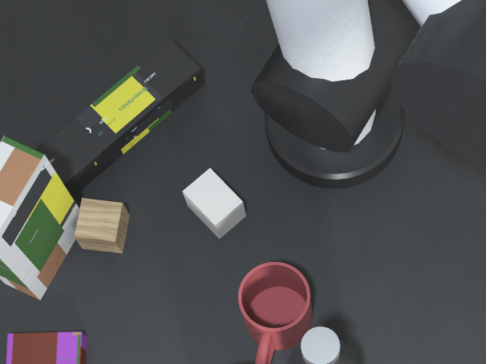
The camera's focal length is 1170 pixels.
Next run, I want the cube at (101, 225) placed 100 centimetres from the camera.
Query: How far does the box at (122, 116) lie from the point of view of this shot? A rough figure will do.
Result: 116 centimetres, roughly.
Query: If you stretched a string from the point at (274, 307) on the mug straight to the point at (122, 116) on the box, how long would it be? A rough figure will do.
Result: Around 24 centimetres.
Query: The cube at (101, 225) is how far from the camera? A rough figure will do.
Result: Looks like 112 centimetres.
